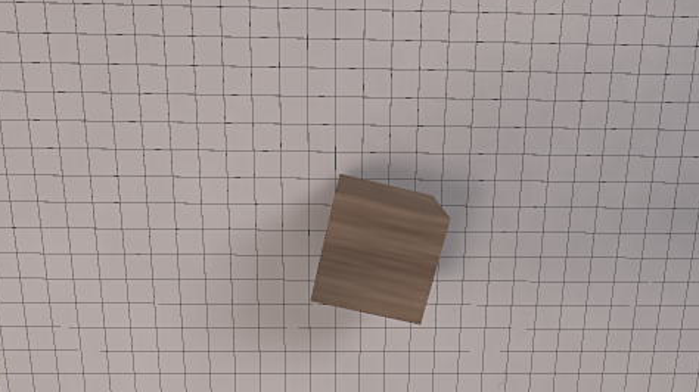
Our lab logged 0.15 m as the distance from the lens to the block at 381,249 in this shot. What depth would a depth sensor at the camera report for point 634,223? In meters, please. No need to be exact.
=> 0.18
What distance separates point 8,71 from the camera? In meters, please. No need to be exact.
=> 0.18
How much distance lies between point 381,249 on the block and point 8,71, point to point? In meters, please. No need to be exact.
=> 0.14
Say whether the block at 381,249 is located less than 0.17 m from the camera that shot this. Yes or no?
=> yes
